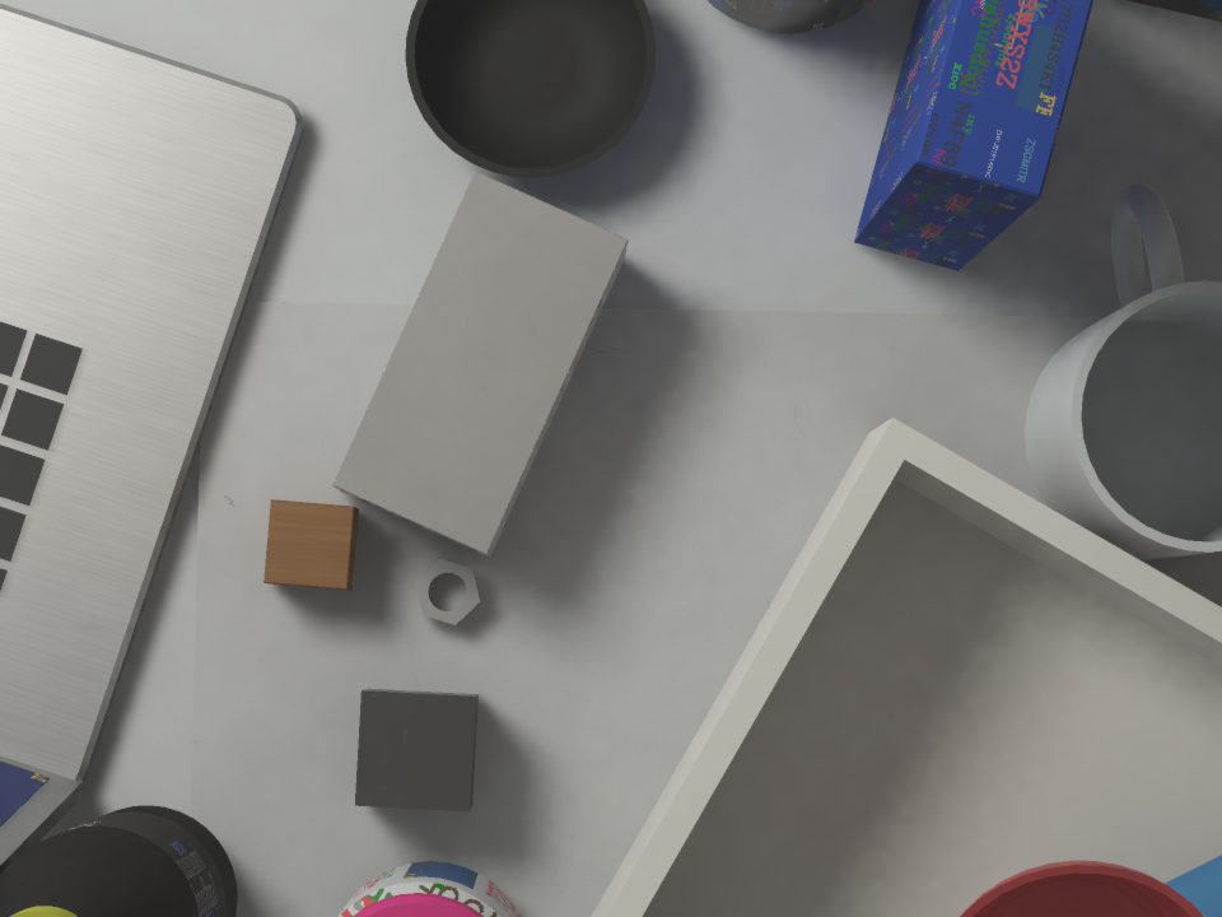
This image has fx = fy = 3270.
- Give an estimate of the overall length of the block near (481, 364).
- I'd put the block near (481, 364) at 10.9 cm.
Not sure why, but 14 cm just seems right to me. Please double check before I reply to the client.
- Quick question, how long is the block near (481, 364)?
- Approximately 10.9 cm.
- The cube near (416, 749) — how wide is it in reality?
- Roughly 3.7 cm.
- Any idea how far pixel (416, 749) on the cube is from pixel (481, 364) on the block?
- Approximately 12.3 cm.
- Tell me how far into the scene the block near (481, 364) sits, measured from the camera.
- The block near (481, 364) sits about 103.2 cm away.
